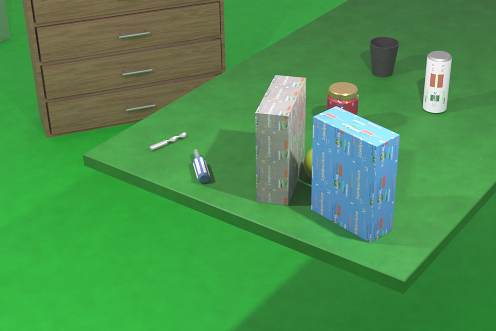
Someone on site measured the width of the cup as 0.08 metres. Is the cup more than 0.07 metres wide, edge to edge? yep
